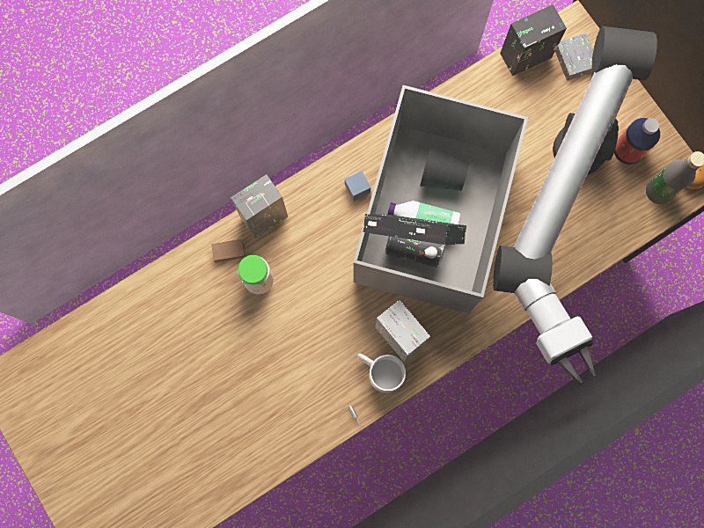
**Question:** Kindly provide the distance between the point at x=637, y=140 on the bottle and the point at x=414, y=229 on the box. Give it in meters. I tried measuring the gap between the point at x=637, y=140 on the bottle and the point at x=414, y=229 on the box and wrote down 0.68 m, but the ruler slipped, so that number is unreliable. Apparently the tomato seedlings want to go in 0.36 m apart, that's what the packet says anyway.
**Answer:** Somewhere around 0.56m.

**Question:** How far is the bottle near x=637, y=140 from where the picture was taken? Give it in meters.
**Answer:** Approximately 1.89m.

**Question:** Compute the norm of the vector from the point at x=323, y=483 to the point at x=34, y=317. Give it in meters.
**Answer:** About 0.99m.

